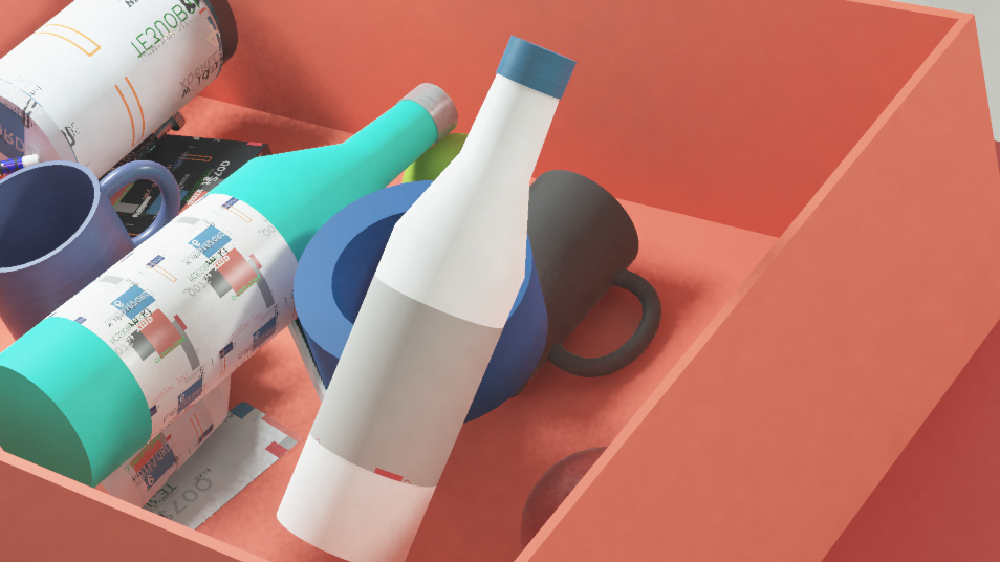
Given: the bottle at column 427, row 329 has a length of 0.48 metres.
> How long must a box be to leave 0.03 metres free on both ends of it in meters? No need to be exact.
It works out to 0.54 metres.
